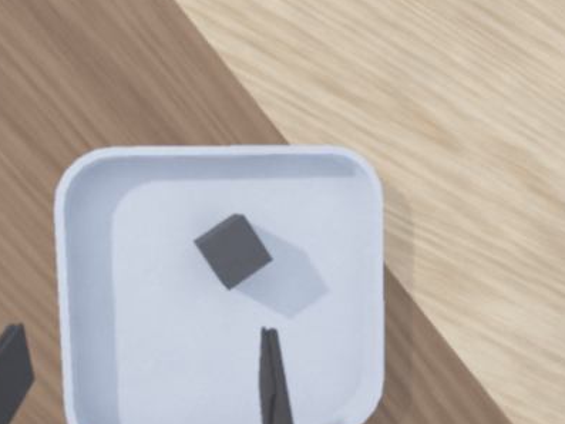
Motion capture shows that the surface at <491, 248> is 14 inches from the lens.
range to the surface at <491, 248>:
14 inches
